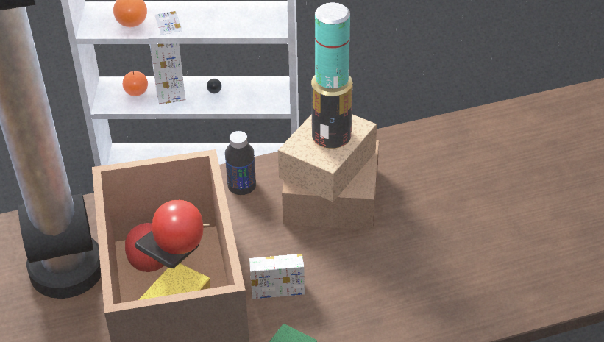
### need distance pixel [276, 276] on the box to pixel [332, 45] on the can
0.4 m.

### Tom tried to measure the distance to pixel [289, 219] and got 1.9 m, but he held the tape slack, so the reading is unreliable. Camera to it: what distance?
1.8 m.

